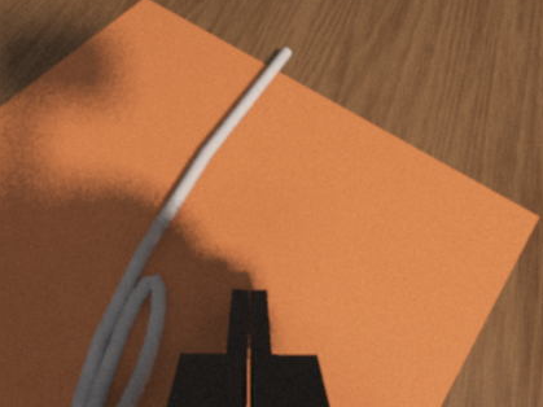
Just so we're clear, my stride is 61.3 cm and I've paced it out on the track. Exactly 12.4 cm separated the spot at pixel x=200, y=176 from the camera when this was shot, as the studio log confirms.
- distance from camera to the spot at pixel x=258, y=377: 6.5 cm
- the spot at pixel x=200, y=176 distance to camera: 12.4 cm
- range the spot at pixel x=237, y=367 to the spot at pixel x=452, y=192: 9.1 cm
